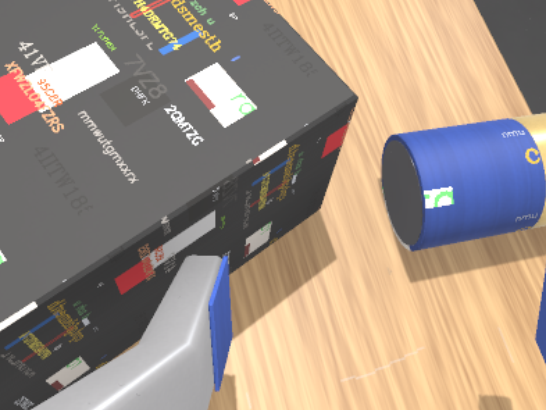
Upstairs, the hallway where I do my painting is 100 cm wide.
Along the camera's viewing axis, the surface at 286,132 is 13 cm out.
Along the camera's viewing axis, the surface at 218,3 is 15 cm out.
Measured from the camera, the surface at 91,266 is 12 cm away.
